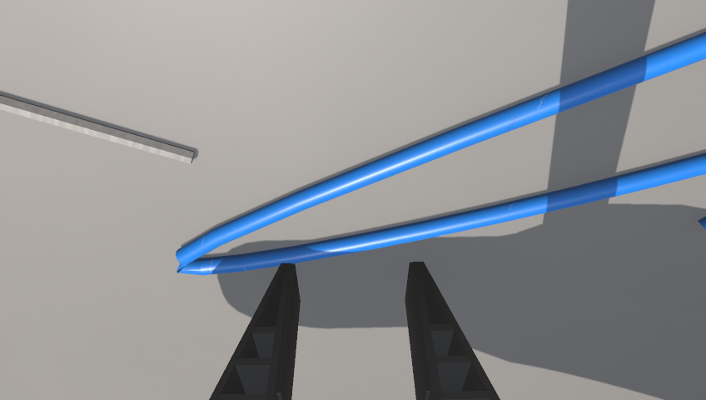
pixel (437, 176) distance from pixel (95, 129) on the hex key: 7.9 cm
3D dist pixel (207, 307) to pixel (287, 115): 7.9 cm
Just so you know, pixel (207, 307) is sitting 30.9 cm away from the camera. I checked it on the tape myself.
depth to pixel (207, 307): 30.9 cm
